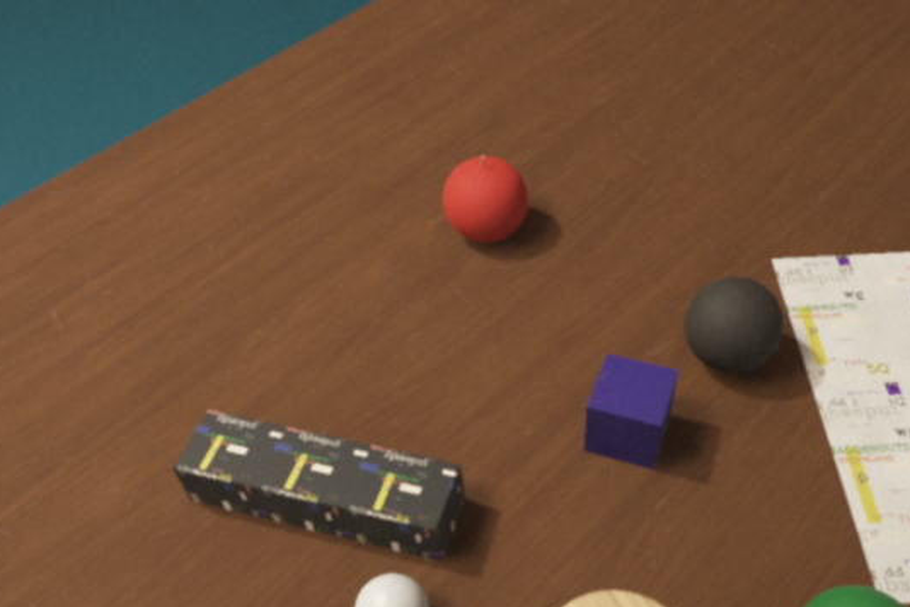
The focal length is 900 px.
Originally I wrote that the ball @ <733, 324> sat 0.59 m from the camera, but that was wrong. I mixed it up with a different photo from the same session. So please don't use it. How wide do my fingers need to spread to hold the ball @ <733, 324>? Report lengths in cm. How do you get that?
Depth: about 60.9 cm
Endpoints: (691, 345), (778, 302)
Size in pixels = sqrt((778 - 691)^2 + (345 - 302)^2) = 97 px
Actual size = depth * size in pixels / focal length = 60.9 * 97 / 900 = 6.6 cm
